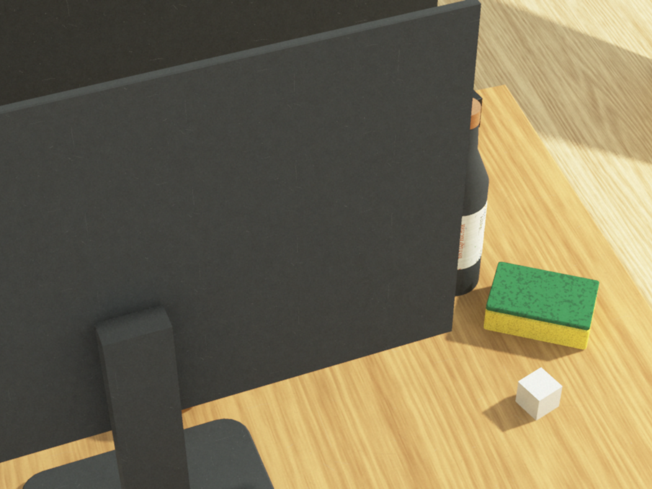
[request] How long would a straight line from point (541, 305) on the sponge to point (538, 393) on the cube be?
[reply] 11.2 cm
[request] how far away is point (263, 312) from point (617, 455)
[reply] 40.6 cm
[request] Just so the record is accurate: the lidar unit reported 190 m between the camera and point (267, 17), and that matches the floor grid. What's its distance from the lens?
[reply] Roughly 191.8 cm. The 190 m figure must have the wrong number or unit.
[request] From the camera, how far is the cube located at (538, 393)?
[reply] 138.6 cm
